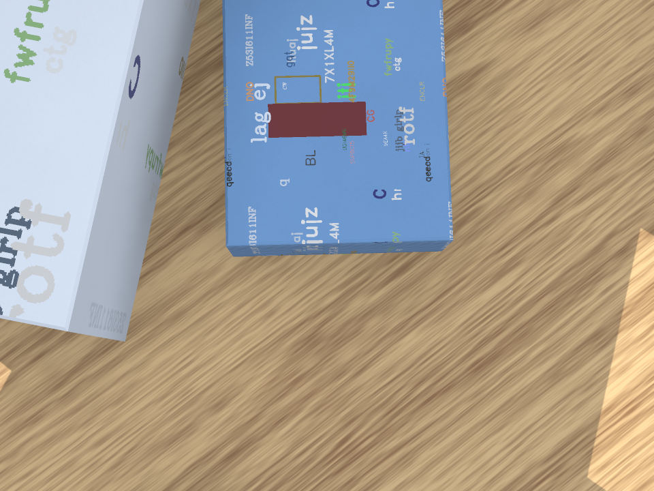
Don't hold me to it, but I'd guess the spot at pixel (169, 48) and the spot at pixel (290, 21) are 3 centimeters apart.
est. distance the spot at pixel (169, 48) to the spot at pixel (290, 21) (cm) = 4
